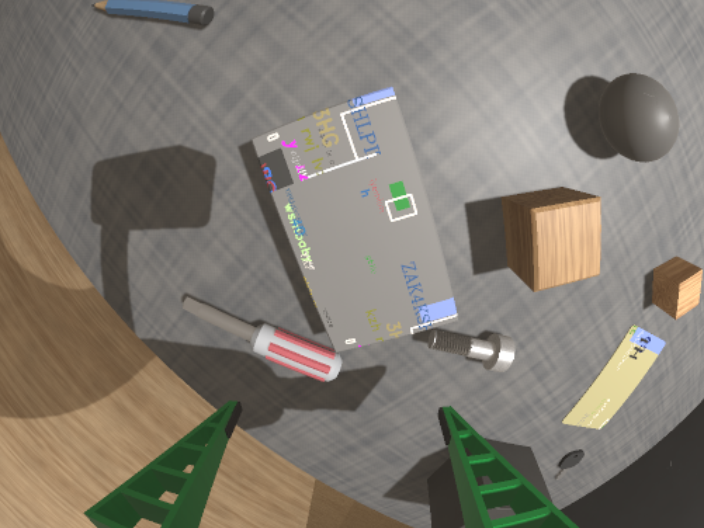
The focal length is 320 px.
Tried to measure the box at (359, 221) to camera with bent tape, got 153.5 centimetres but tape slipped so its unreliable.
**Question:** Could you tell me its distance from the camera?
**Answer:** Estimated at 11.8 centimetres.

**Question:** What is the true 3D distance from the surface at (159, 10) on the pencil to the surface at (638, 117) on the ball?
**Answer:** roughly 21.9 centimetres

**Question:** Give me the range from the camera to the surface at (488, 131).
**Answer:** Depth: 12.3 centimetres.

